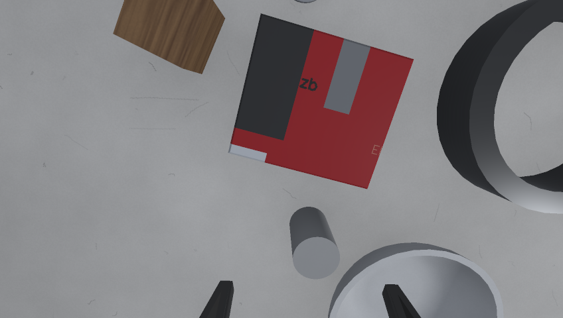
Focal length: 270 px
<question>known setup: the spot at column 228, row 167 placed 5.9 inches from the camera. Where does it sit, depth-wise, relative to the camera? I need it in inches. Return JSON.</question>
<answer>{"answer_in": 5.9}</answer>
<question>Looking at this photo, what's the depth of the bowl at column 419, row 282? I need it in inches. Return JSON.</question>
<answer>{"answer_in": 6.4}</answer>
